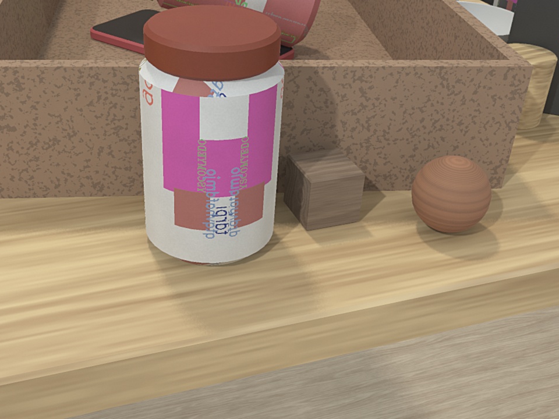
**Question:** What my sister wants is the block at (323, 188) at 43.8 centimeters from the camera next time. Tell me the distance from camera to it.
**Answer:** 36.5 centimeters.

